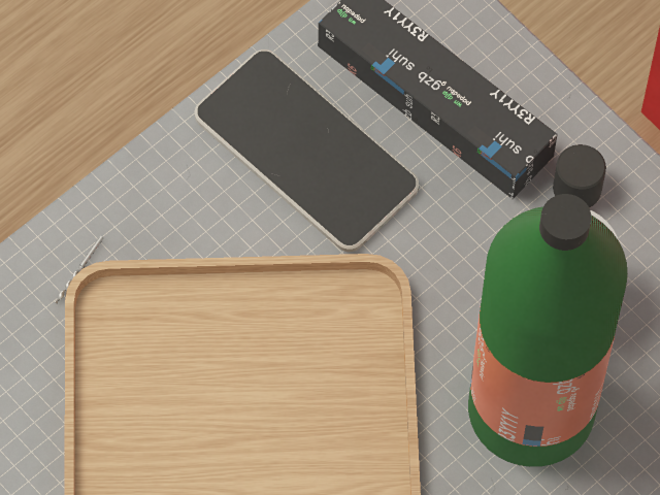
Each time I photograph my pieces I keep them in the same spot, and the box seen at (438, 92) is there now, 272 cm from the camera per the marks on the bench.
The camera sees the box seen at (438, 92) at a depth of 272 cm.
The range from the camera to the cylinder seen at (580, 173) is 269 cm.
